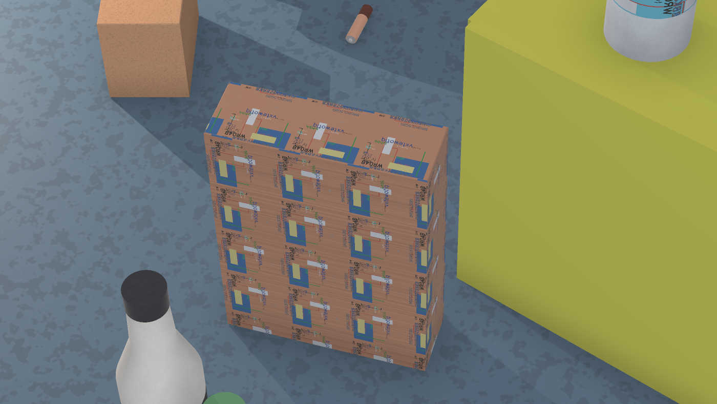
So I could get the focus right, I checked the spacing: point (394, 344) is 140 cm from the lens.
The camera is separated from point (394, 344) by 140 cm.
